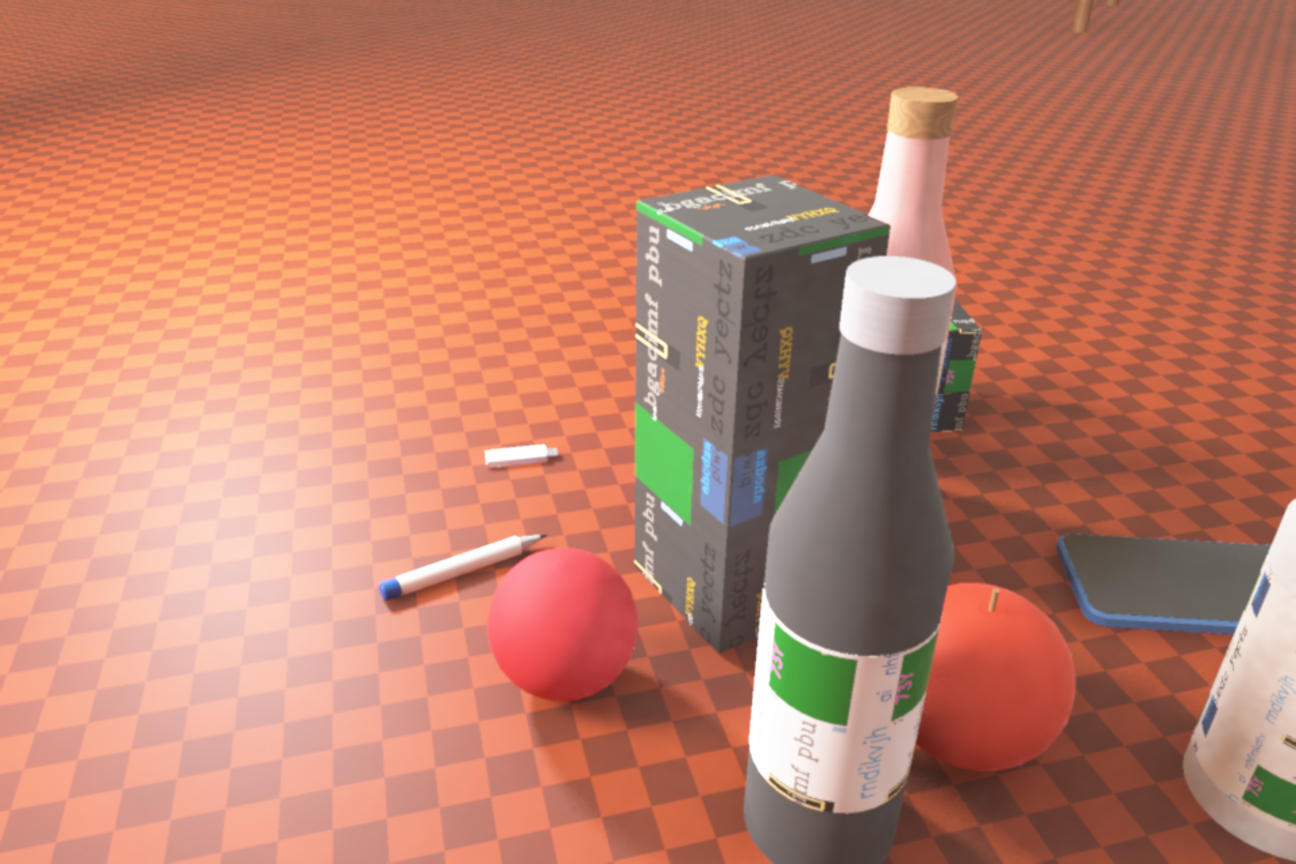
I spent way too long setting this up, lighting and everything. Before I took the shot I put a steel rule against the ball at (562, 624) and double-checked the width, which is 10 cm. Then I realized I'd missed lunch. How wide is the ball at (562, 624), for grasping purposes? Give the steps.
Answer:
Real size = 10.0 cm (your figure)
So the width is 10.0 cm.
